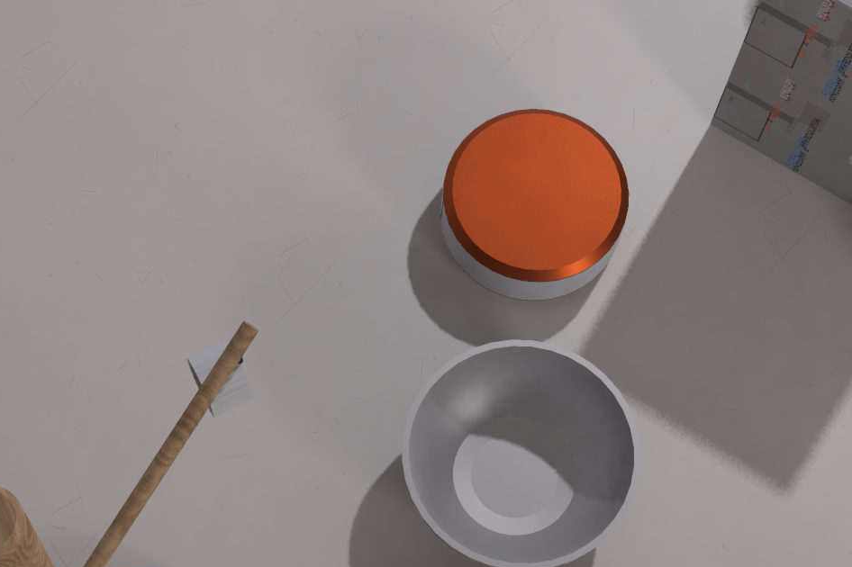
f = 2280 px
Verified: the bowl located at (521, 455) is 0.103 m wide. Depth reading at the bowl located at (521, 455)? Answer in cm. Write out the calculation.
True size ≈ 10.3 cm, as given
Edges: (417, 507), (626, 402)
Apparent size = sqrt((626 - 417)^2 + (507 - 402)^2) = 234 px
Distance from the camera = focal length * true size / apparent size = 2280 * 10.3 / 234 = 100.4 cm
